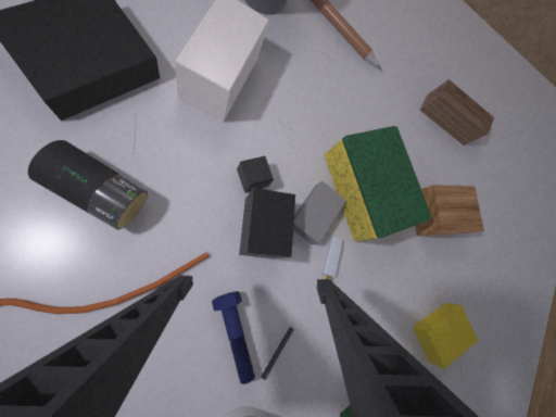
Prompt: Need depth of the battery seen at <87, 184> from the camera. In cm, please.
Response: 17.5 centimeters.

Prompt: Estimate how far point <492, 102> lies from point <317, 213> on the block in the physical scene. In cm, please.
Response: 30.3 centimeters.

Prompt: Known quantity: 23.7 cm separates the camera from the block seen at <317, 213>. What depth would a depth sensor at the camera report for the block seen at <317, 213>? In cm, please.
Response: 23.7 centimeters.

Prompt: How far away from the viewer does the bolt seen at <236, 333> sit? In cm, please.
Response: 19.9 centimeters.

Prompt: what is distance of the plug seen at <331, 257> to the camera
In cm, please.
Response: 24.2 centimeters.

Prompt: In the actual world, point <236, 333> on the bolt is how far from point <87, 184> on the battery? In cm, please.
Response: 14 centimeters.

